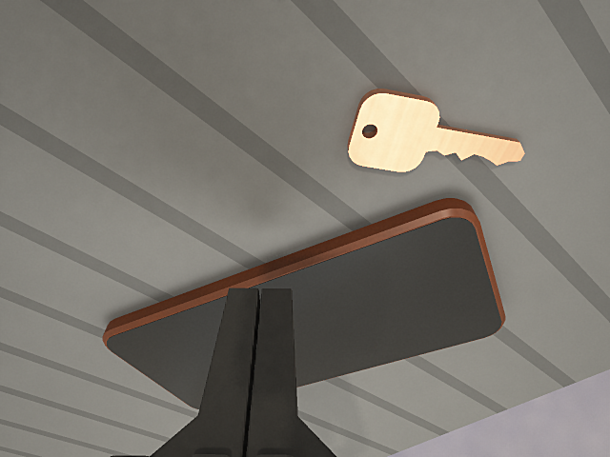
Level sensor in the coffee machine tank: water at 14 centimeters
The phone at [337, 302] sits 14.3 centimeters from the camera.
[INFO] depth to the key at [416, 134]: 10.7 centimeters
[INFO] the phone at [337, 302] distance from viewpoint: 14.3 centimeters
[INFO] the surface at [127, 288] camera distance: 15 centimeters
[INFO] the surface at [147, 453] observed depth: 24.7 centimeters
